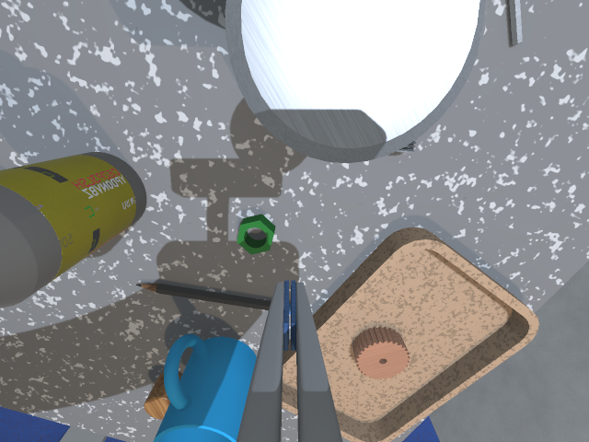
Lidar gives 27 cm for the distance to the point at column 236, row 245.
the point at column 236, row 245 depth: 27 cm.
